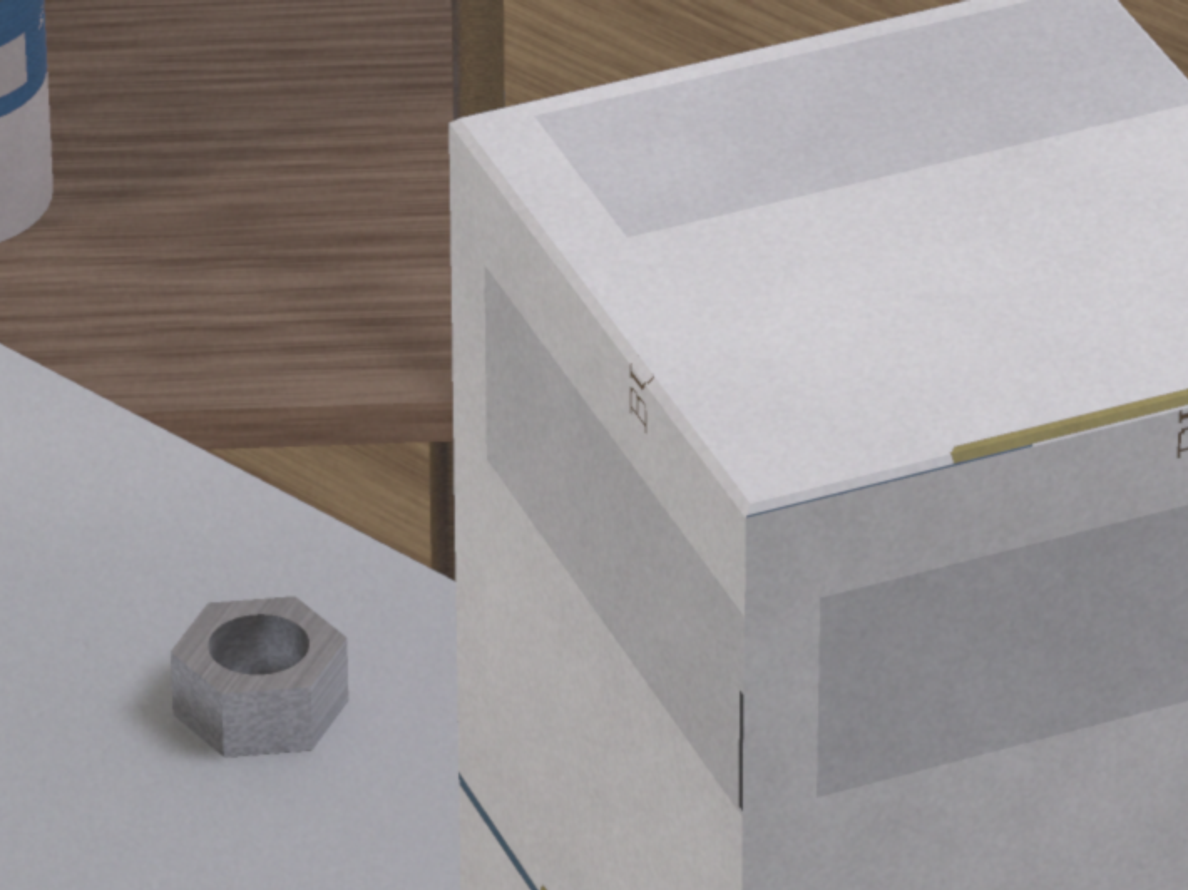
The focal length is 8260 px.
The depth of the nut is 1.027 m.
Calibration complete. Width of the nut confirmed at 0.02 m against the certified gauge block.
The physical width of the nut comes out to 0.02 m.
